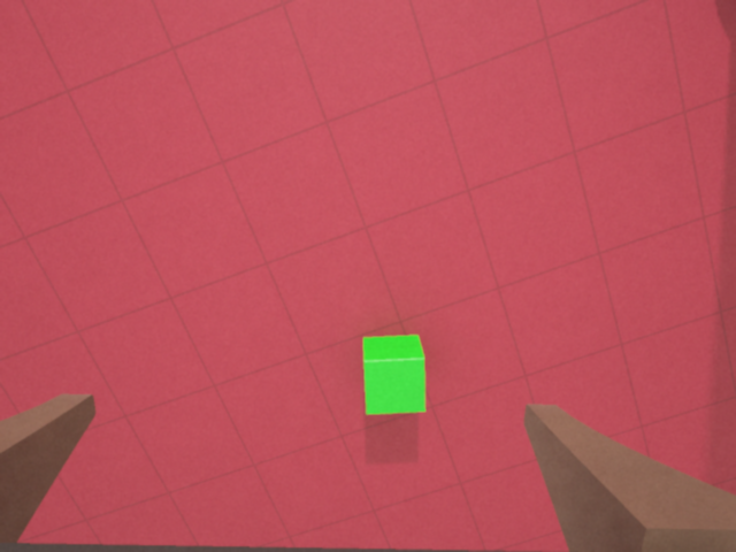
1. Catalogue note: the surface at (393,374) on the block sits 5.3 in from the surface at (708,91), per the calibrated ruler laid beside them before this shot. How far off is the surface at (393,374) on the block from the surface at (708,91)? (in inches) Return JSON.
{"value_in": 5.3}
